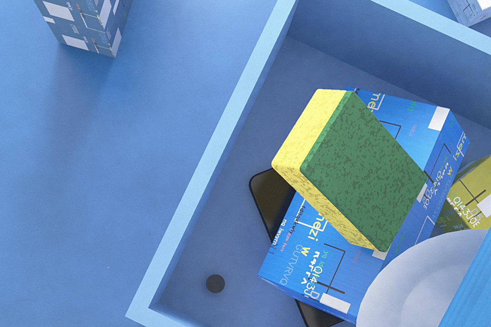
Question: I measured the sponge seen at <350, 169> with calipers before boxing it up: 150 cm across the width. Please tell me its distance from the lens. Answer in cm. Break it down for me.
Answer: 150 cm can't be right, so I'll go by the picture.
Real size ≈ 7.7 cm
Opposite edges: (314, 208), (389, 132)
Apparent size = √((389 - 314)² + (208 - 132)²) = 107 px
Focal length ≈ 830 px
Depth = focal length · real size / apparent size = 830 · 7.7 / 107 = 59.7 cm
